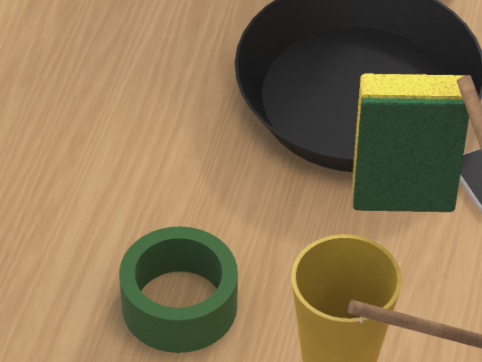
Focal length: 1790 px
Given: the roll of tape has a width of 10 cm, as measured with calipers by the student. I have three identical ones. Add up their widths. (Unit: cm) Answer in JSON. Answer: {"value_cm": 30}
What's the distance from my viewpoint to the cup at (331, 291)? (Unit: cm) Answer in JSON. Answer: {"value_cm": 127}
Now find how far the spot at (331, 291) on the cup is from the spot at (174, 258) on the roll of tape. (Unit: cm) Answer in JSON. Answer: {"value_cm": 34}
